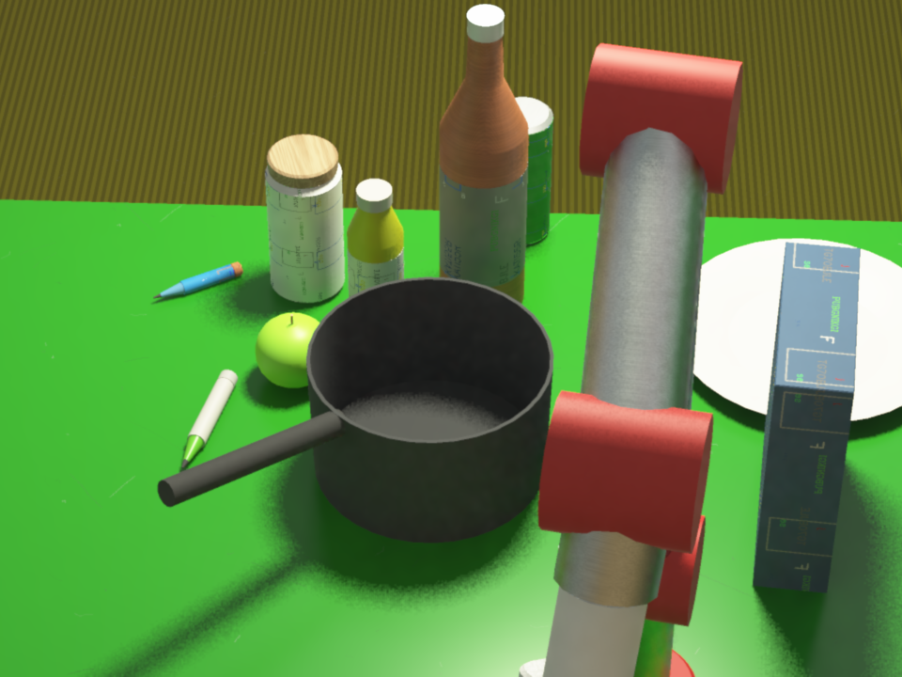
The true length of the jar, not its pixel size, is 0.15 meters.
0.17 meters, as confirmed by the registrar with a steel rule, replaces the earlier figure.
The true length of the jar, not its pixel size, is 0.17 meters.
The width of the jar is 0.07 meters.
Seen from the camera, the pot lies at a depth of 2.58 meters.
